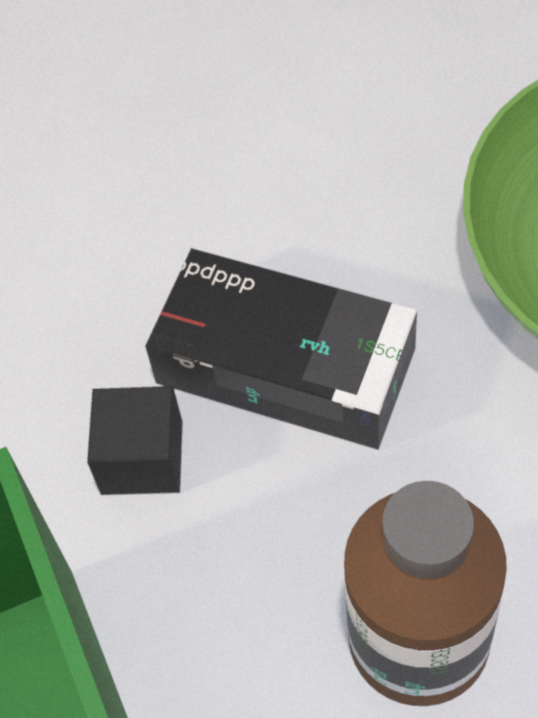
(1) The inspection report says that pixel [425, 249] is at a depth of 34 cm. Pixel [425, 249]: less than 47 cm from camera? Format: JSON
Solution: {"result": true}
